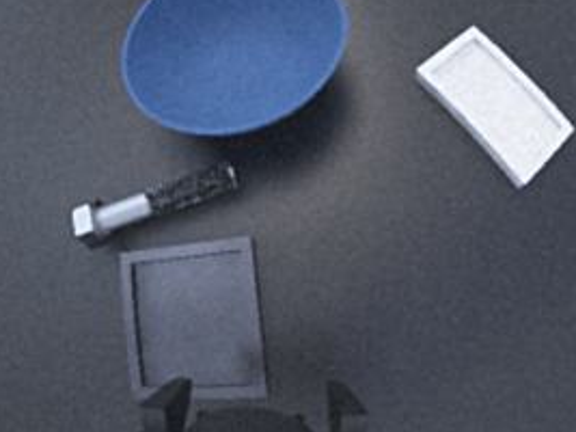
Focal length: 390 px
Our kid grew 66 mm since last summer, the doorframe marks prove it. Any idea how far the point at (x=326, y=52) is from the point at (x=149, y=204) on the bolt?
154 mm.
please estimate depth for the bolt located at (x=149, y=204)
244 mm.
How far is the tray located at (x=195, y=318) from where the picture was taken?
247 mm.
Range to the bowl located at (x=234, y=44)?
285 mm.
